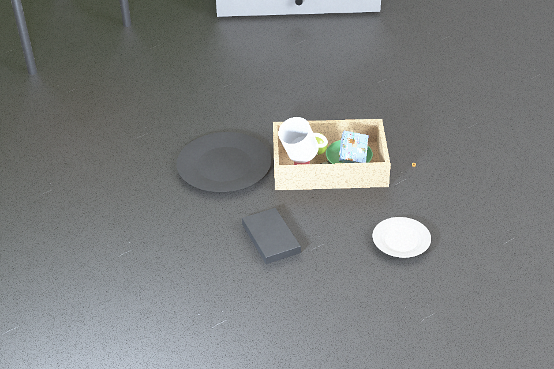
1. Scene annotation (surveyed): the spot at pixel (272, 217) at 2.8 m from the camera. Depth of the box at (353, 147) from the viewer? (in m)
2.96 m.
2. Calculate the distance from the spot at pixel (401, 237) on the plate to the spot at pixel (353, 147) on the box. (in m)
0.37 m.
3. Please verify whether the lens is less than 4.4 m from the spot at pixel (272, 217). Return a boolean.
True
